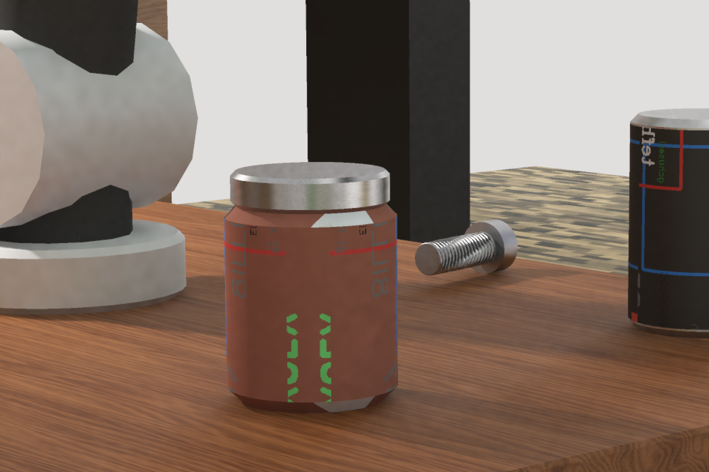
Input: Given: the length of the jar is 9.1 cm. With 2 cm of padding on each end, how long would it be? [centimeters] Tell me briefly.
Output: That comes to 13.1 cm.
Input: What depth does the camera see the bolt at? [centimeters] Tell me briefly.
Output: The camera is separated from the bolt by 104.6 cm.
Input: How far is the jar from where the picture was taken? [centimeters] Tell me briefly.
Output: The distance between the lens and the jar is 75.6 cm.
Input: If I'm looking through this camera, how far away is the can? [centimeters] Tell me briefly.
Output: The z-distance from the camera to the can is 89 cm.
